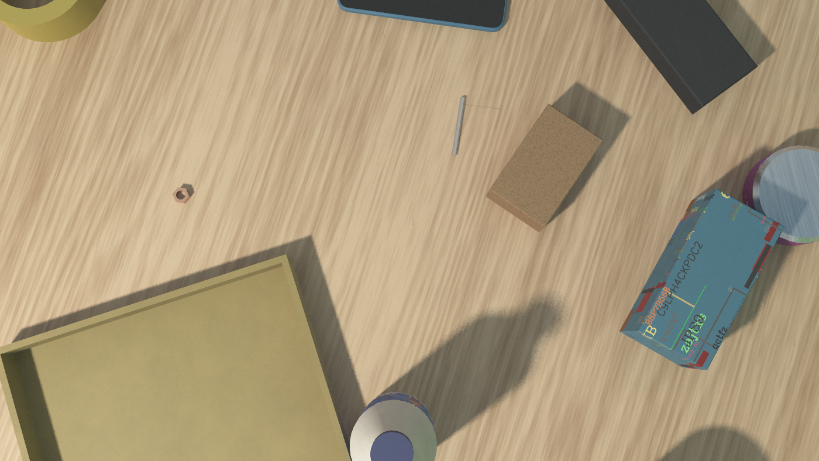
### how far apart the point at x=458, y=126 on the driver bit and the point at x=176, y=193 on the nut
about 25.8 centimeters

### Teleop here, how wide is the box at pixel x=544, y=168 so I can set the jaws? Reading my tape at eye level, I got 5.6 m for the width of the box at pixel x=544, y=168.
About 5.6 centimeters, going by the photo. Is 5.6 m a typo?

